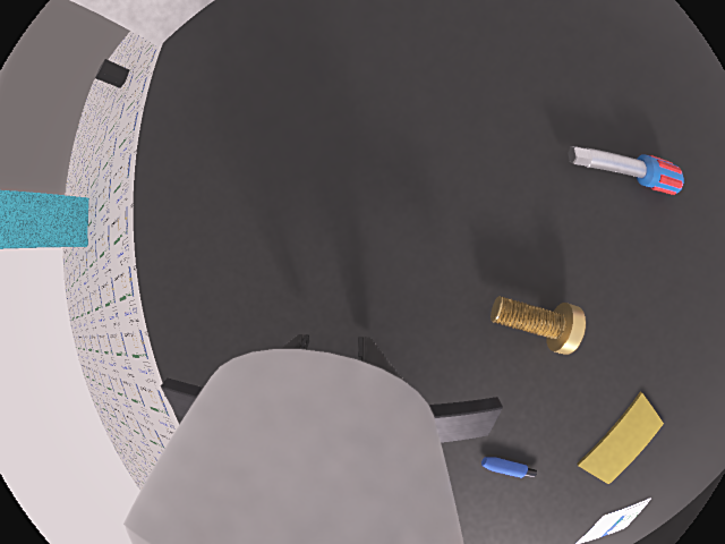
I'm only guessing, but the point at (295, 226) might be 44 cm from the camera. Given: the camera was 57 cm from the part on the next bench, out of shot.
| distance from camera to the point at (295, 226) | 13 cm. |
